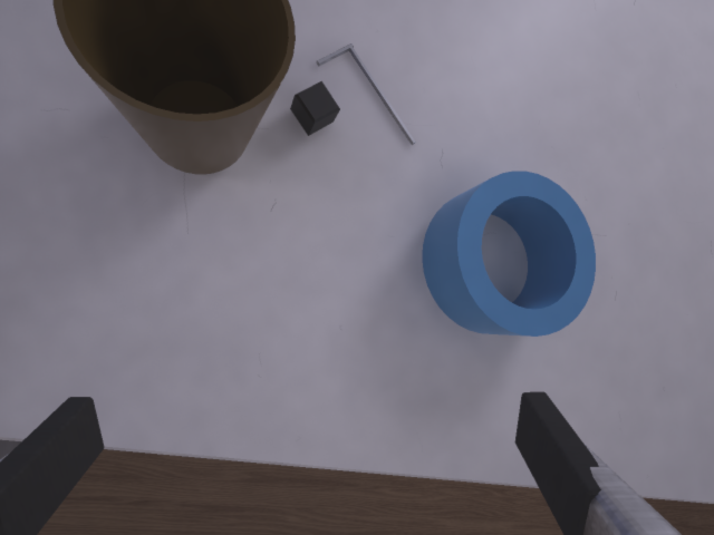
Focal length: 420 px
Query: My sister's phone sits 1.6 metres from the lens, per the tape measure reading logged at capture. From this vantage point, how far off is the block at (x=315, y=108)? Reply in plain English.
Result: Somewhere near 0.268 metres.
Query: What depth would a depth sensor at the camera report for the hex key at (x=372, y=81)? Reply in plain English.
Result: Its depth is about 0.305 metres.
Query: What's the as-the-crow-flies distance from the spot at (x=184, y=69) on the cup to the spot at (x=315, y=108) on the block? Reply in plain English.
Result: Just about 0.082 metres.
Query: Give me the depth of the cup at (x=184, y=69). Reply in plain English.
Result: It's roughly 0.253 metres from the lens.
